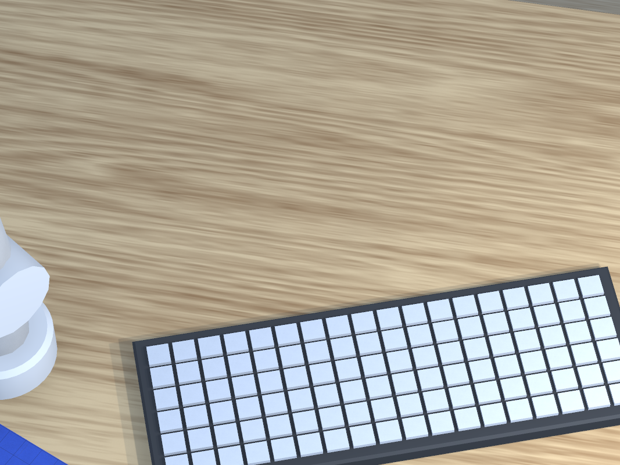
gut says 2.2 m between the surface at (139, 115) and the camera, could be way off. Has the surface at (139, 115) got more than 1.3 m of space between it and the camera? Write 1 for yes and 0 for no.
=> 1
